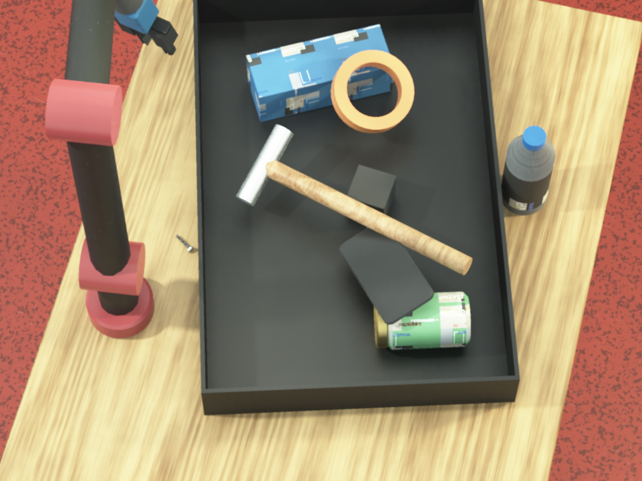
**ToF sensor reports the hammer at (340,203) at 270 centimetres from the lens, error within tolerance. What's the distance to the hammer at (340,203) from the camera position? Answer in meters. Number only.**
2.7

